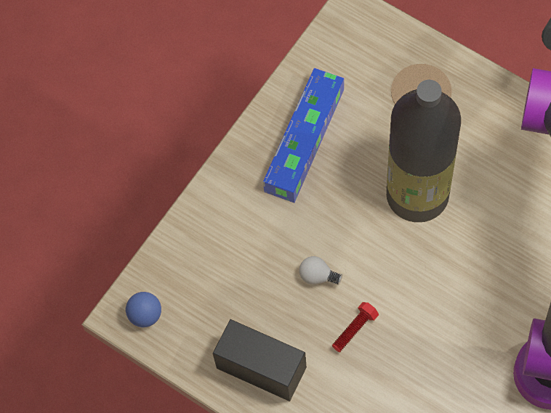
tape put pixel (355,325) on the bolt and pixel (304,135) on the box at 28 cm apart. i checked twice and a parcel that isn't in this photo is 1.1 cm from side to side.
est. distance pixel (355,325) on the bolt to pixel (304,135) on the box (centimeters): 28
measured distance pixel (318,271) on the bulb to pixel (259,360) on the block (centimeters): 16
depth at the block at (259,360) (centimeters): 193
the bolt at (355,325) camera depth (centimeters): 199
